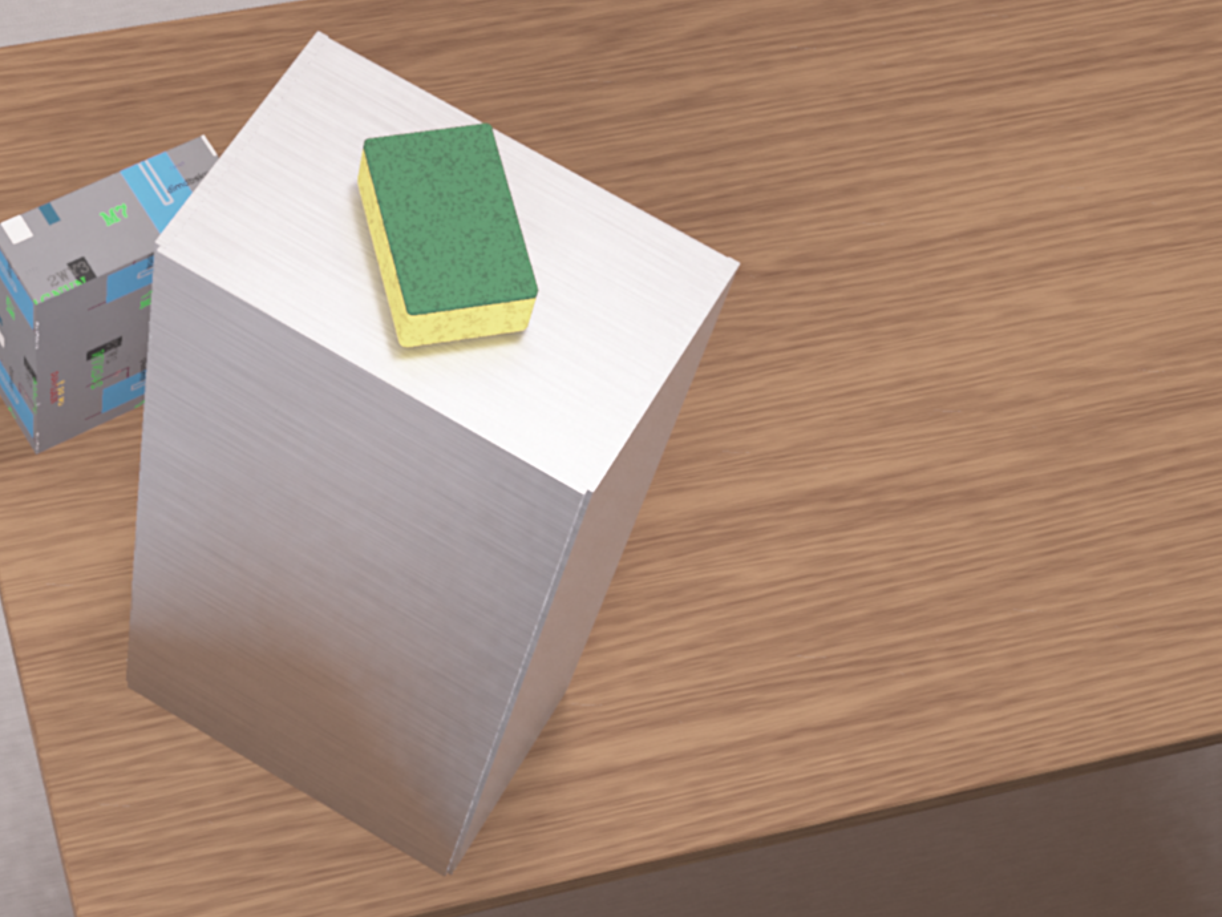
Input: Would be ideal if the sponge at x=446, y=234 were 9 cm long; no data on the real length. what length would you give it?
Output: 11 cm
